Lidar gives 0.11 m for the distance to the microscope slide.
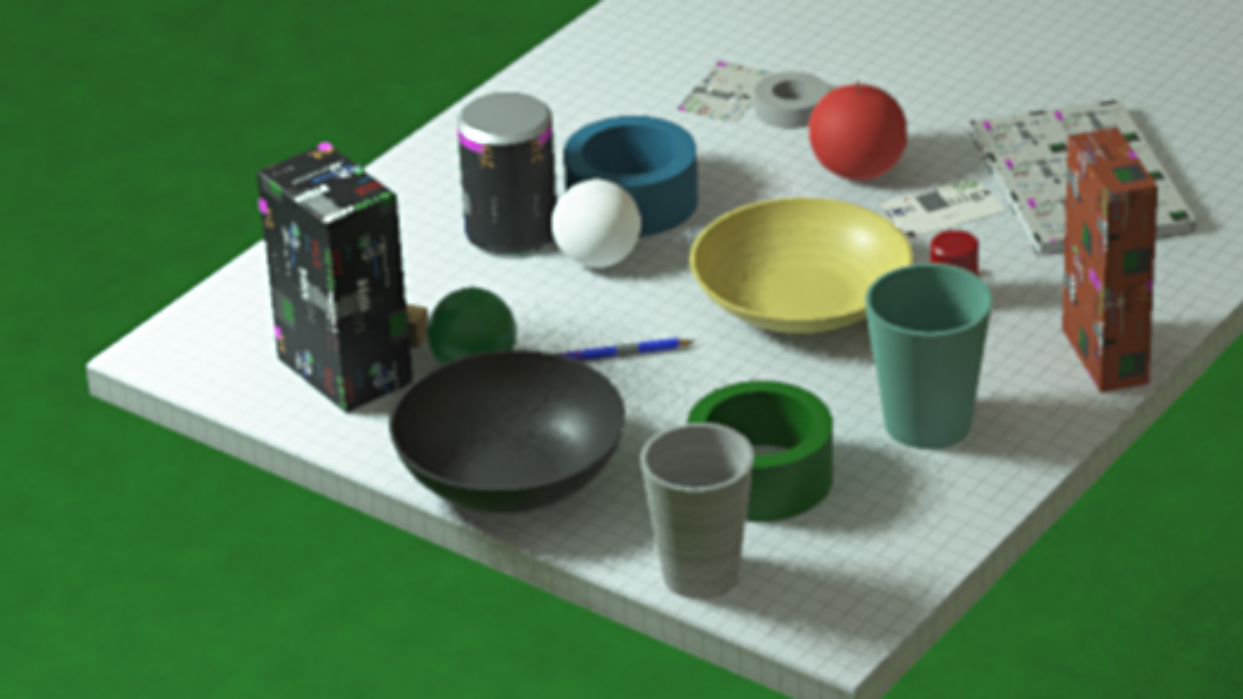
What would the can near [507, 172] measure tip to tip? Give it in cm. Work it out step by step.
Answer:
Depth ~ 283.9 cm
Edges: (503, 92), (512, 254)
Span in pixels = sqrt((512 - 503)**2 + (254 - 92)**2) = 162 px
Focal length ~ 3690 px
Physical span = depth * span in pixels / focal length = 283.9 * 162 / 3690 = 12.5 cm
